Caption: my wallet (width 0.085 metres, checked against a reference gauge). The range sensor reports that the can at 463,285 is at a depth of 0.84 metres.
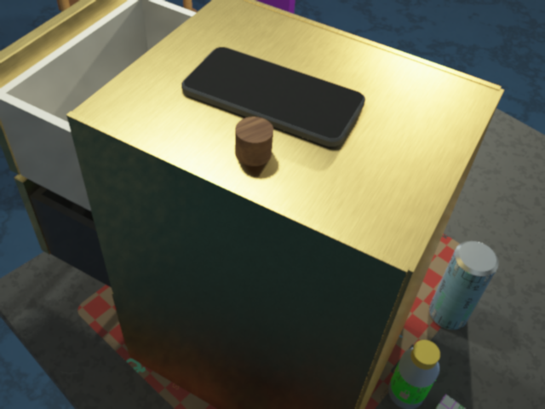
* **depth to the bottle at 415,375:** 0.78 metres
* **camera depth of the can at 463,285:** 0.84 metres
